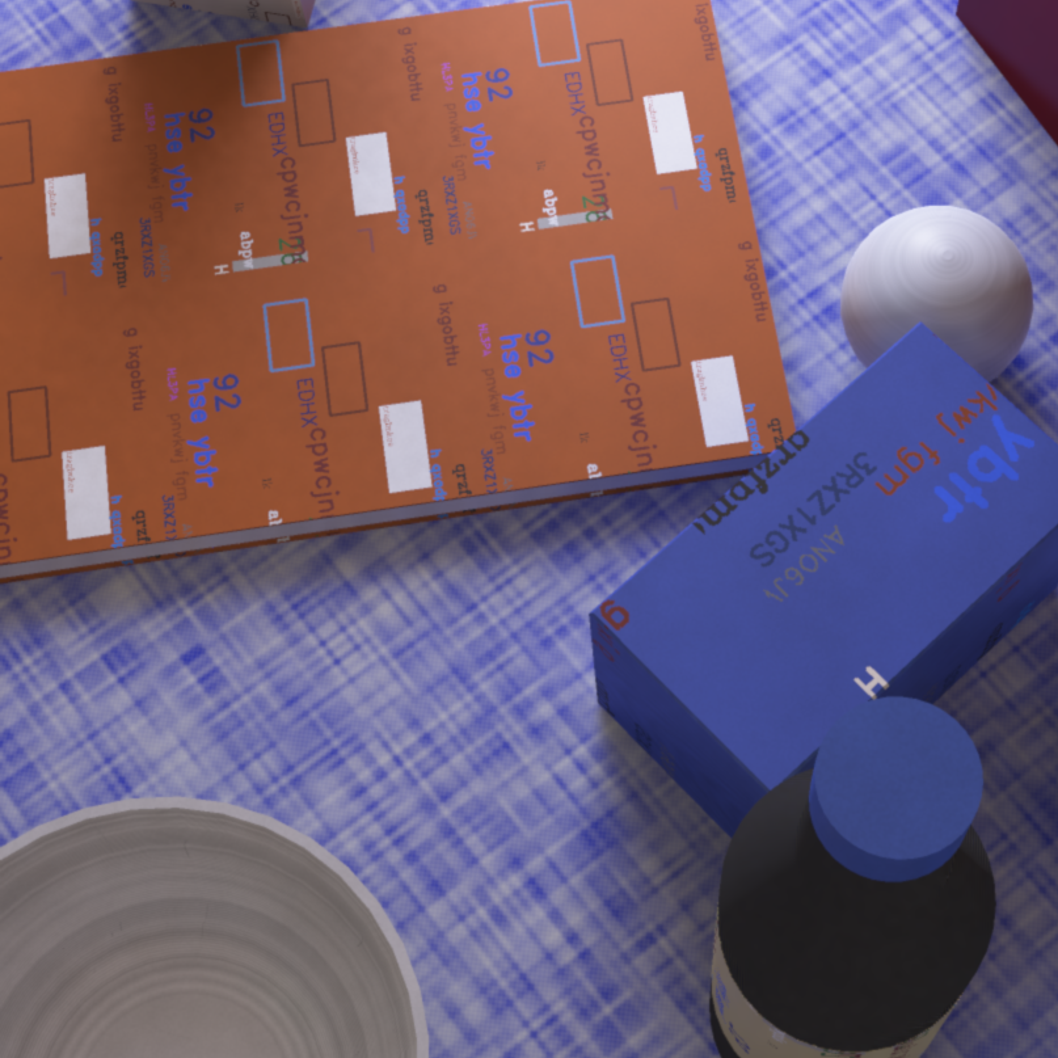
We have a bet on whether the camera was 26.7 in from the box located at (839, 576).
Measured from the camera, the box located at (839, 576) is 22.6 in away.
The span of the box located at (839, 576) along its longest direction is 5.5 in.
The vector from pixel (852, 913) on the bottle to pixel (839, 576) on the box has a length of 6.2 in.
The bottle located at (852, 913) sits 17 in from the camera.
